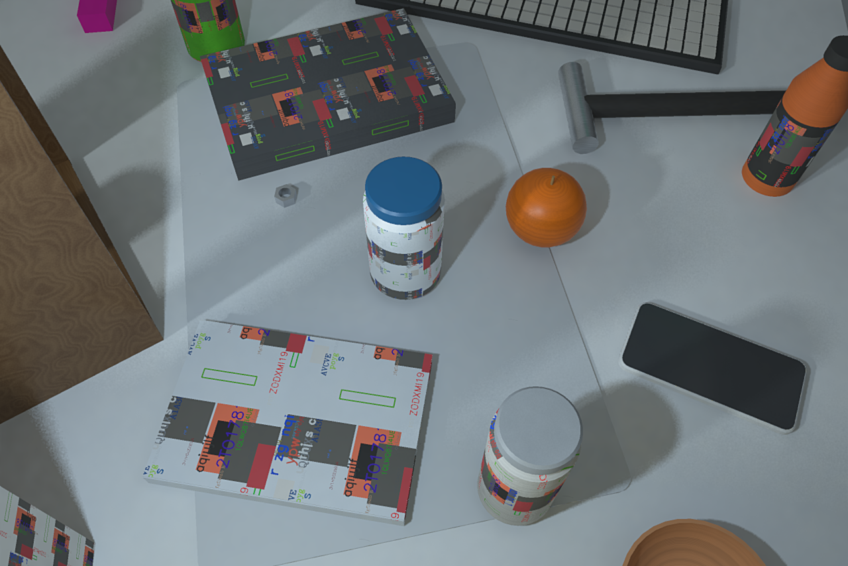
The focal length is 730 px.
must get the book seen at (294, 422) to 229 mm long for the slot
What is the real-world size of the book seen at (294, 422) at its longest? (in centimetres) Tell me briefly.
Around 20.5 cm long.
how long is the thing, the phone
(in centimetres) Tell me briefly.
Roughly 15.1 cm at its longest.
